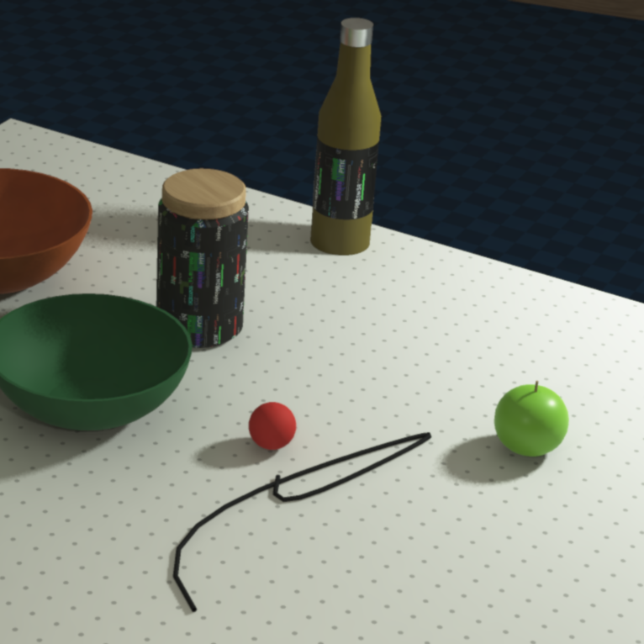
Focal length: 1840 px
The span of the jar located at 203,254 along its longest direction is 0.16 meters.
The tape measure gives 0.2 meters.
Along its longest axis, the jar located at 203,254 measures 0.2 meters.
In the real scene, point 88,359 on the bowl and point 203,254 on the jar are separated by 0.17 meters, point to point.
